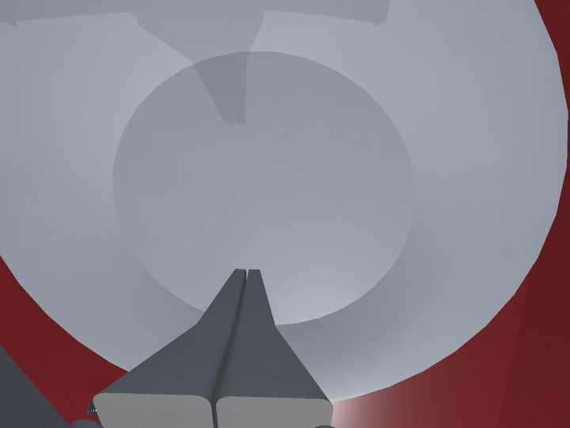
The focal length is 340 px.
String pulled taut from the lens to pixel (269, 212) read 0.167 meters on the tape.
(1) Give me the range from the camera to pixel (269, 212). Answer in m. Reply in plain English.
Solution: Measured from the camera, pixel (269, 212) is 0.167 meters away.
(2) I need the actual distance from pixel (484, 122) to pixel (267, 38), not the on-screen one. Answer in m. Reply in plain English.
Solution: Taking depth into account, pixel (484, 122) and pixel (267, 38) are 0.092 meters apart.
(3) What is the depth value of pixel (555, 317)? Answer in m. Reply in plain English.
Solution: The camera sees pixel (555, 317) at a depth of 0.199 meters.
